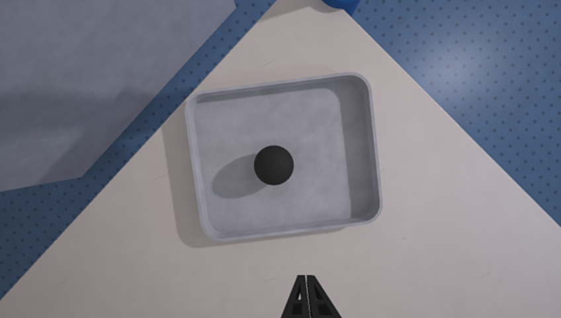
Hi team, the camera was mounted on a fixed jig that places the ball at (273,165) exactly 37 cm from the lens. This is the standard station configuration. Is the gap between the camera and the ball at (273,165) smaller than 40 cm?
yes
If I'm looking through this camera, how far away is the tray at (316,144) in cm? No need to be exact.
43
